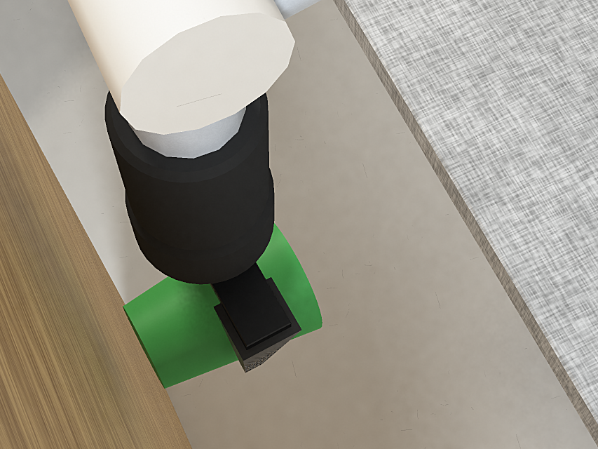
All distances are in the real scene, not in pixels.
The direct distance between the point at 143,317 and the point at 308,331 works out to 9.8 cm.
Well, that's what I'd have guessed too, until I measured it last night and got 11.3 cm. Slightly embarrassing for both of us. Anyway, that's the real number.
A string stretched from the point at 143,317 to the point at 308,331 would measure 11.3 cm.
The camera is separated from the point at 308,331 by 73.7 cm.
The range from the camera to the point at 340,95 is 196.5 cm.
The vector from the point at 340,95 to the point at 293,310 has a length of 128.8 cm.
